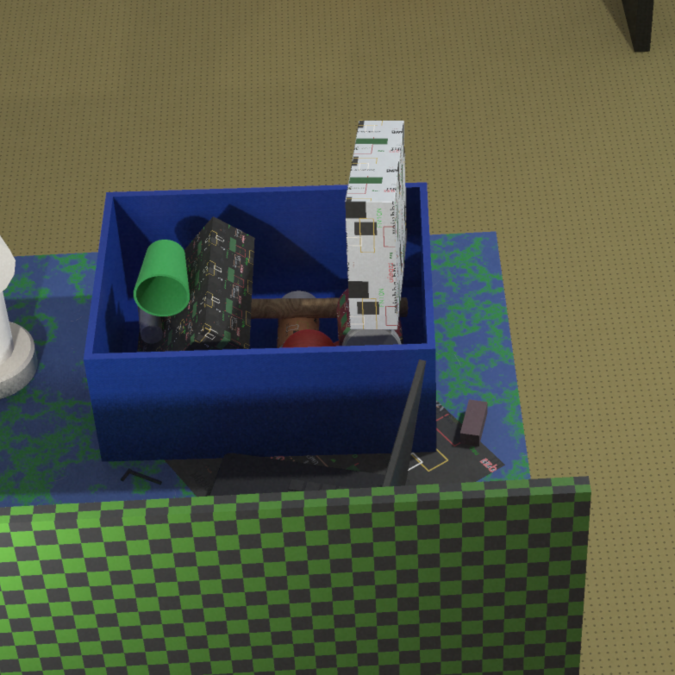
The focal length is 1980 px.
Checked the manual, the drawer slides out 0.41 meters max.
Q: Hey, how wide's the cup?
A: 0.06 meters.
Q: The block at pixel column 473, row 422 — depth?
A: 2.37 meters.
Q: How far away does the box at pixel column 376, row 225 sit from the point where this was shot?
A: 2.21 meters.
